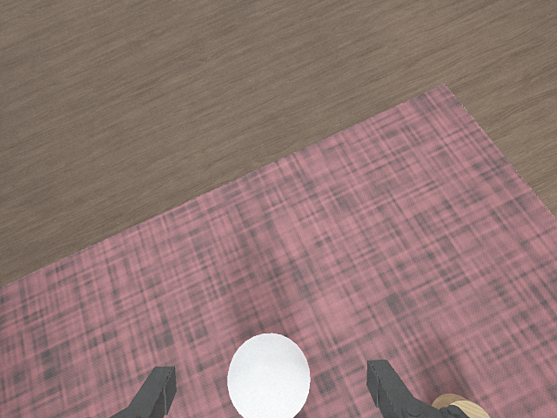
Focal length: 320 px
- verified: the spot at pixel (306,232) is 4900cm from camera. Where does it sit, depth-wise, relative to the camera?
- About 28cm, going by the photo. Is 4900cm a typo?
